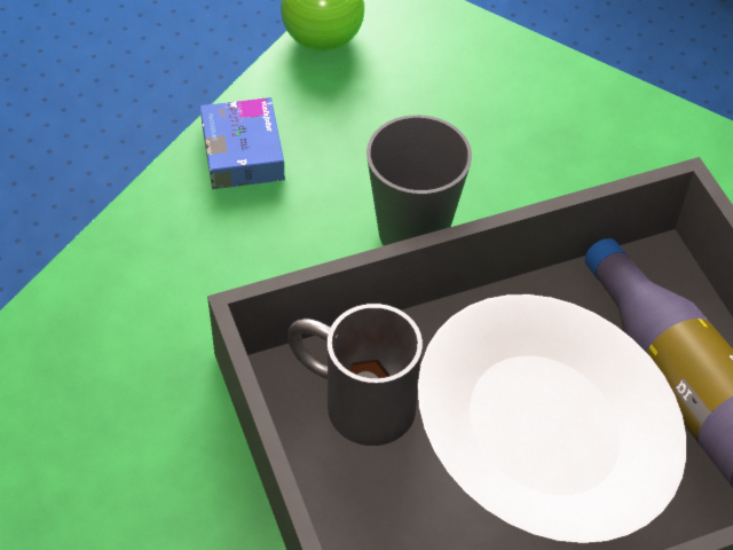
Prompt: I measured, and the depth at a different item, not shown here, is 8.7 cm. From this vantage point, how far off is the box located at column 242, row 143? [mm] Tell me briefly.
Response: Its depth is about 1133mm.

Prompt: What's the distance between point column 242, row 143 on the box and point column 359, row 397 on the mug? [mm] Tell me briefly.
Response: ~291mm

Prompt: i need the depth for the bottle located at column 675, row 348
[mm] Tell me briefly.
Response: Roughly 967mm.

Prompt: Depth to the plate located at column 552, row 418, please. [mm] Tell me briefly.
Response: Close to 940mm.

